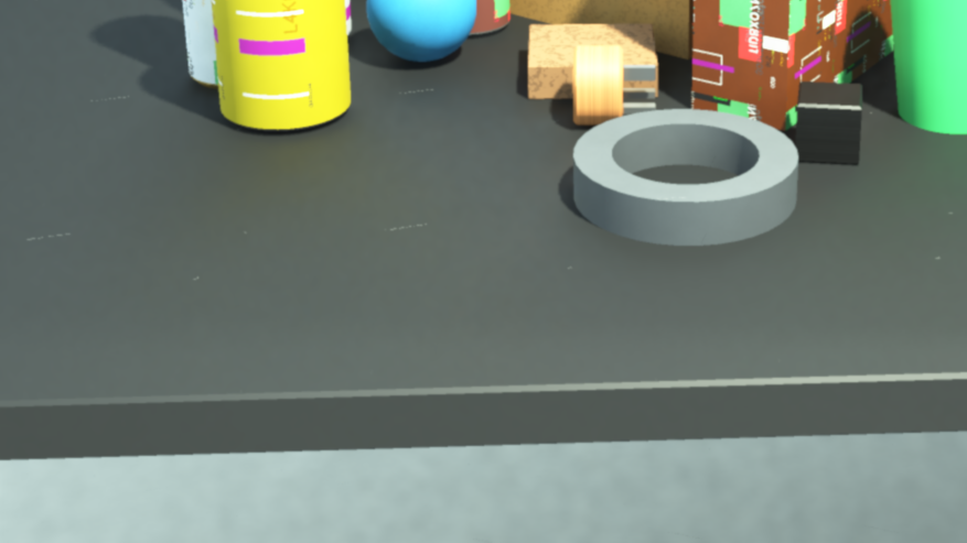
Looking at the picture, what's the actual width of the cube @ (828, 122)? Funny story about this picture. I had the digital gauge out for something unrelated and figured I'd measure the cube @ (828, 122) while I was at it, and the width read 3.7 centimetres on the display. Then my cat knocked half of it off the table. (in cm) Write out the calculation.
Real span ≈ 3.7 cm (given)
Answer: 3.7 cm
